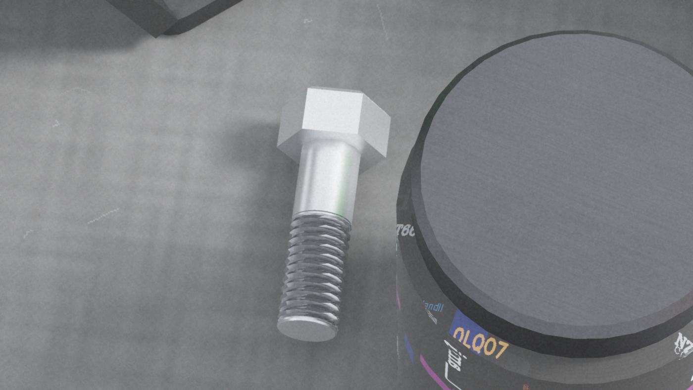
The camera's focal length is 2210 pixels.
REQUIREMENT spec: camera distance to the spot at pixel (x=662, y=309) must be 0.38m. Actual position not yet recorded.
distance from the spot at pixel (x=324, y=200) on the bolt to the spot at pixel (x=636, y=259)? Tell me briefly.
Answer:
About 0.136m, straight-line.
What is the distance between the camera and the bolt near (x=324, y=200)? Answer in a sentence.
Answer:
That's 0.564m.
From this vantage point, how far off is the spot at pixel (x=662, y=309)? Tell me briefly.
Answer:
Estimated at 0.44m.
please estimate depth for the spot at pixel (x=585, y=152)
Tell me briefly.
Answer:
Close to 0.455m.
